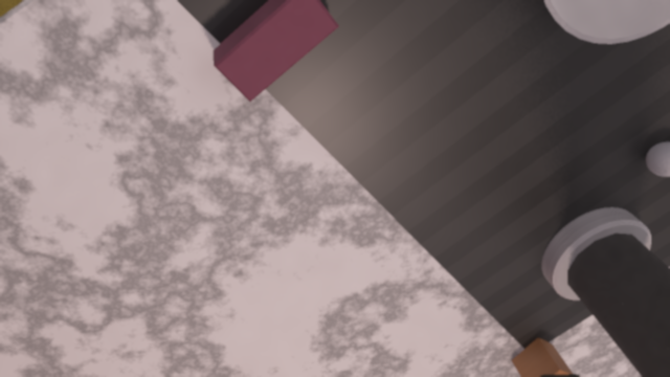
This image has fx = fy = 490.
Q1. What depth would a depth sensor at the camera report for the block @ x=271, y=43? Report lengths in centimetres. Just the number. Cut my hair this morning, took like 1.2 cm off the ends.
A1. 25

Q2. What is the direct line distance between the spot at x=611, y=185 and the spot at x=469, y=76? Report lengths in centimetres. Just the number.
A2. 17

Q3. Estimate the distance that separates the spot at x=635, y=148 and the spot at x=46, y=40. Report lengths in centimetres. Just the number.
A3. 40

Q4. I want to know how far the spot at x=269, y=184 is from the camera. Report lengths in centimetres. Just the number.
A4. 33

